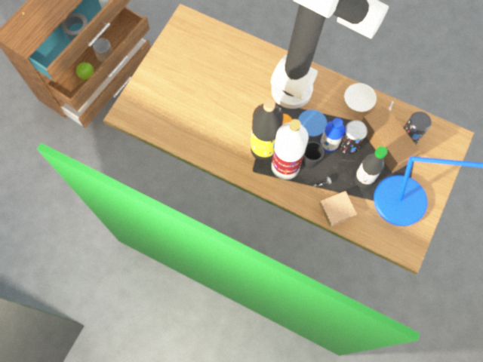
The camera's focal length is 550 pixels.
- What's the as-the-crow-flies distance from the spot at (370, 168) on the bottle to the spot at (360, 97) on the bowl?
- ~0.34 meters
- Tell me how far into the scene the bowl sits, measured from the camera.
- Its depth is about 1.83 meters.
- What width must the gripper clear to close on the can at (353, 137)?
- Around 0.06 meters across.
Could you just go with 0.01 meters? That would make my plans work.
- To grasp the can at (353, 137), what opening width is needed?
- 0.06 meters wide.
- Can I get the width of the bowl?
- About 0.1 meters across.
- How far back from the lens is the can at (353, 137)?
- About 1.65 meters from the camera.
